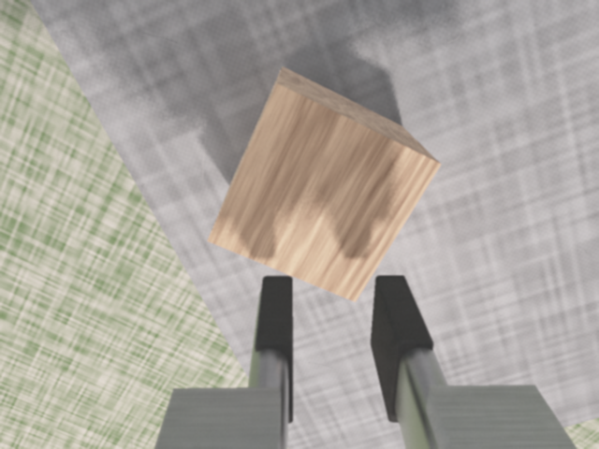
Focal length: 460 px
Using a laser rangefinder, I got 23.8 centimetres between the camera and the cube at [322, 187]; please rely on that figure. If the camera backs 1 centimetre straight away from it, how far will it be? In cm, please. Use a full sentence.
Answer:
That comes to 24.8 centimetres.
